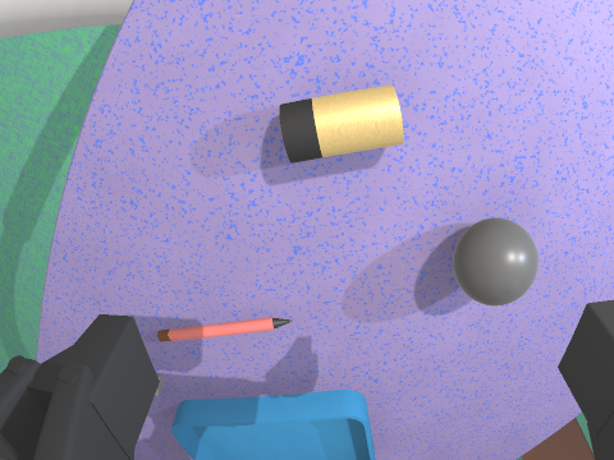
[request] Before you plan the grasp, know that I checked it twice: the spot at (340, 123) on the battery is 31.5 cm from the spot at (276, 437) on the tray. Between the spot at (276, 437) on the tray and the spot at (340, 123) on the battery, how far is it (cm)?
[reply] 31.5 cm
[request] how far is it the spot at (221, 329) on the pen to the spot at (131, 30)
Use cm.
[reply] 20.7 cm
